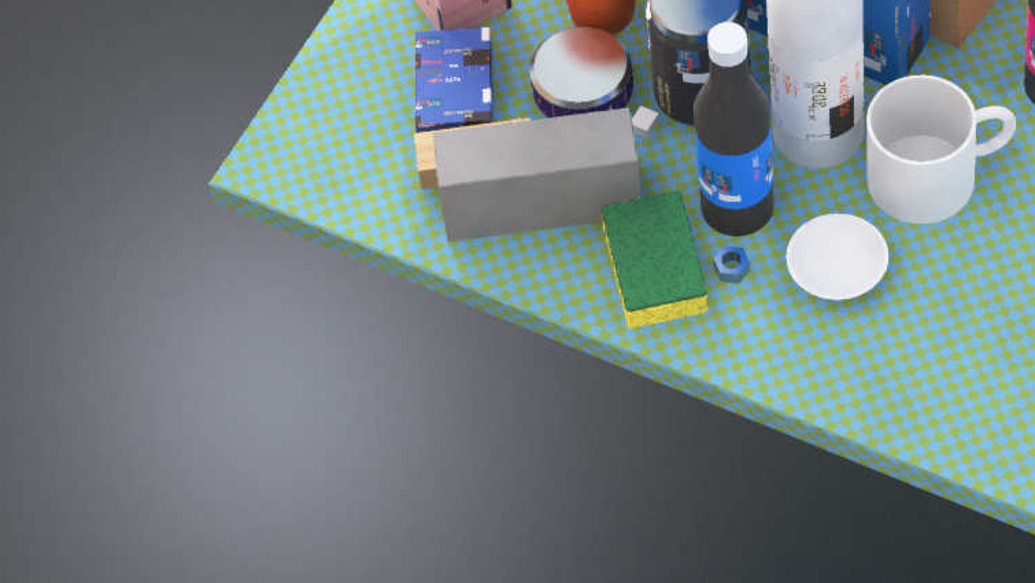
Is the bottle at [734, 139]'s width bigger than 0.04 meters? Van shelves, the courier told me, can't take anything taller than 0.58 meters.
Yes.
